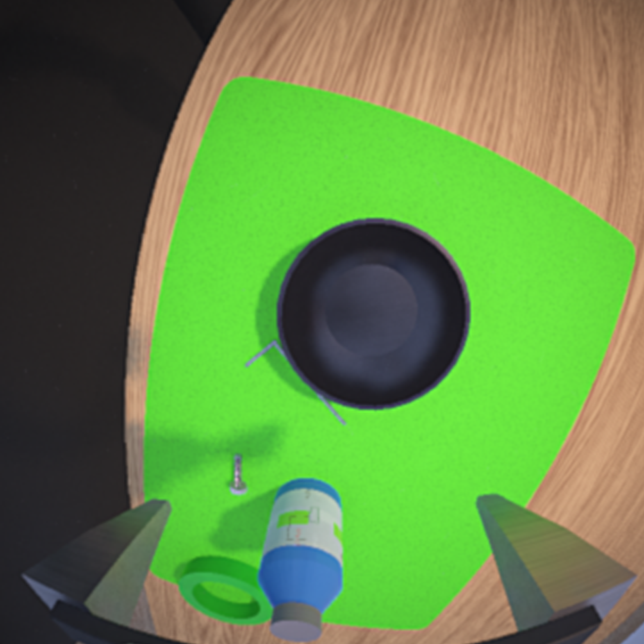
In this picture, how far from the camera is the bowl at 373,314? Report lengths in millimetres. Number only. 217
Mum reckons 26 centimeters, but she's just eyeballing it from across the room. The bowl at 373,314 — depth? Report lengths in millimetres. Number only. 217
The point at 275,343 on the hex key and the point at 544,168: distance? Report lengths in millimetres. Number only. 235
